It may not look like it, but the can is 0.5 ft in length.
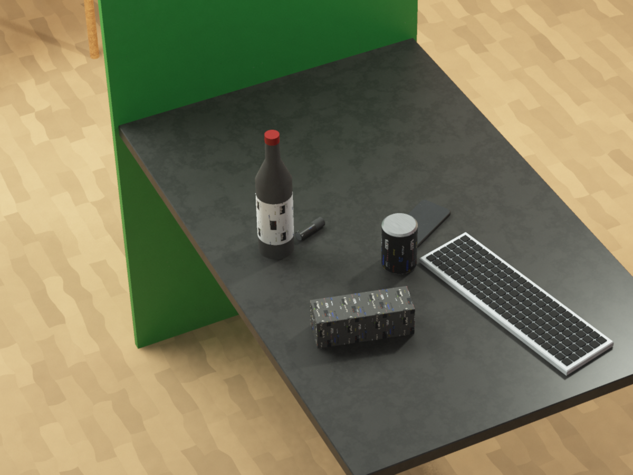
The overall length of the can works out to 0.5 ft.
